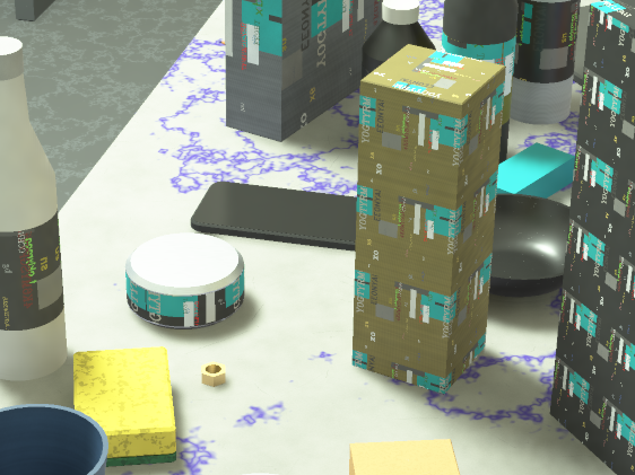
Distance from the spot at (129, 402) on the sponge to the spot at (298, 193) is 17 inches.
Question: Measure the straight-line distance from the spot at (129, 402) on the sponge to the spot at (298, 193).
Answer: 17 inches

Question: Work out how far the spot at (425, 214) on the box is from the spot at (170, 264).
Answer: About 11.2 inches

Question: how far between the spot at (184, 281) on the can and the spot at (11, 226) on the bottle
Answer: About 7.7 inches

